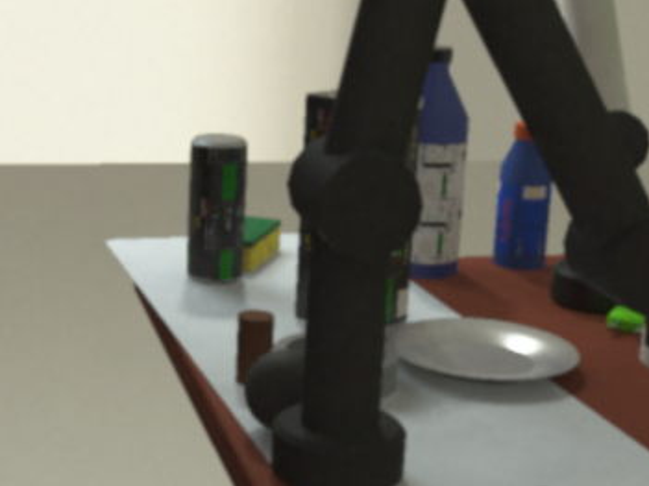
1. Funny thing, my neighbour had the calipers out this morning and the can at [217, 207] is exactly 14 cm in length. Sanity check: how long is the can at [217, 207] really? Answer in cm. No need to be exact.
14
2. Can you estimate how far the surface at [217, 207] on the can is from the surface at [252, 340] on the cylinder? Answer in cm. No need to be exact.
27
